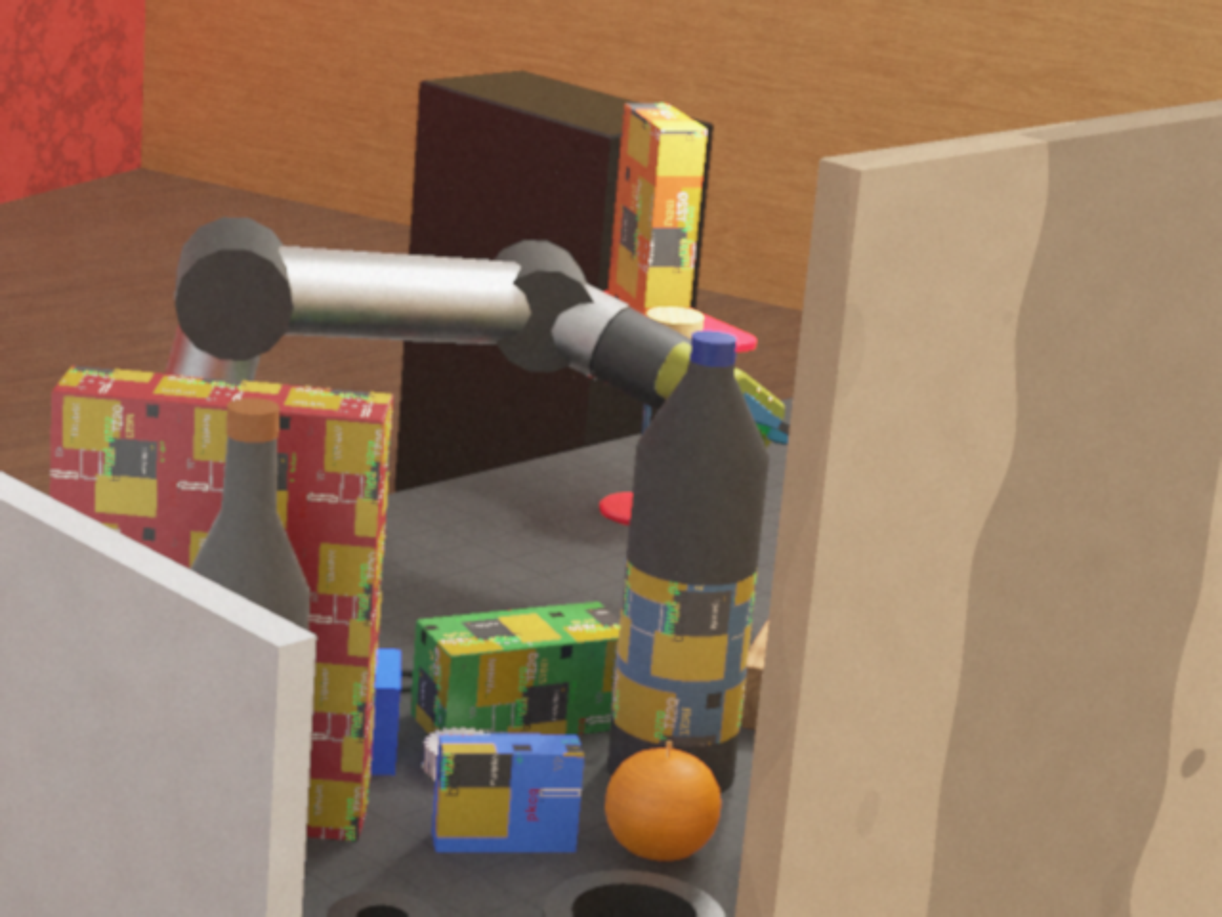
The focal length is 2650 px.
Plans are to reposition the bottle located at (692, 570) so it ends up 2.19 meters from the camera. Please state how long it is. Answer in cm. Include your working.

Depth: about 173.2 cm
Opposite edges: (671, 748), (715, 332)
Span in pixels = sqrt((715 - 671)^2 + (748 - 332)^2) = 418 px
Physical span = depth * span in pixels / focal length = 173.2 * 418 / 2650 = 27.3 cm
